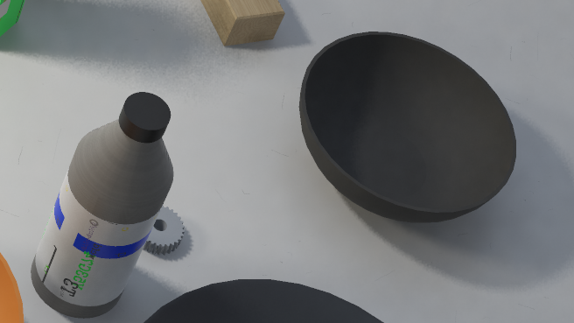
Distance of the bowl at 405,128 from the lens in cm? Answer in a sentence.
It's about 147.2 centimeters away.

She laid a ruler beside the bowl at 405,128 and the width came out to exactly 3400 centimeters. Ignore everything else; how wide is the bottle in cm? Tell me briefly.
6.4 centimeters

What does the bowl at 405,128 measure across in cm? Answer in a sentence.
That 3400 centimeters doesn't fit this picture. I'd estimate 16.6 centimeters.

